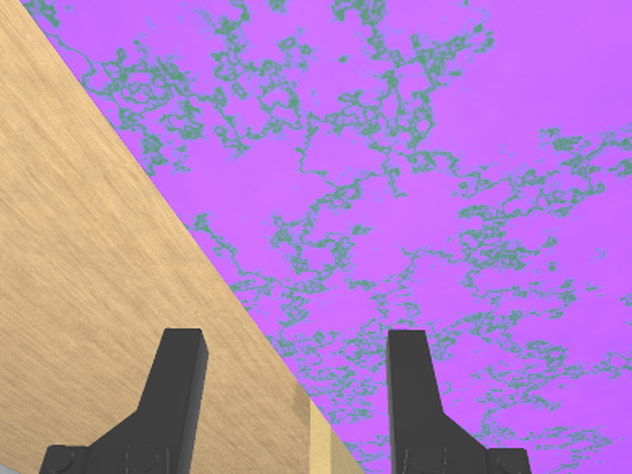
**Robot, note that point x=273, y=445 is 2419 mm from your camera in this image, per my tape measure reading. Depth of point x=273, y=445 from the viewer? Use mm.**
2419

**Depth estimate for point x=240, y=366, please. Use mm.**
1943

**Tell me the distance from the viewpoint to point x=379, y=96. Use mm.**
386

